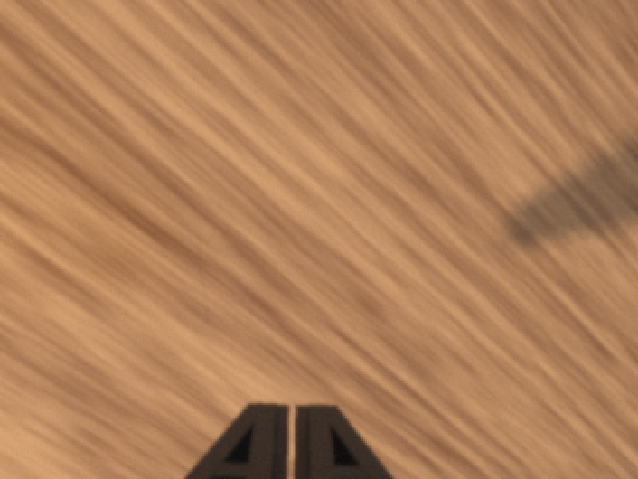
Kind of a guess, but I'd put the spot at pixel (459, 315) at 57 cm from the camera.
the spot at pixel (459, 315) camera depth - 20 cm
